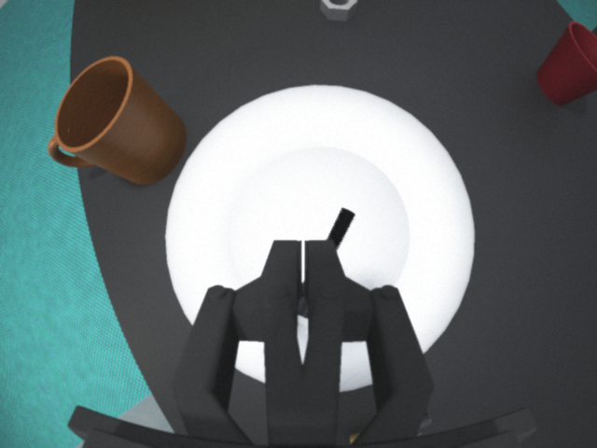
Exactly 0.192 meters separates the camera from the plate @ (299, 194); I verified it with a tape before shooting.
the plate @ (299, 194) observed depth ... 0.192 meters
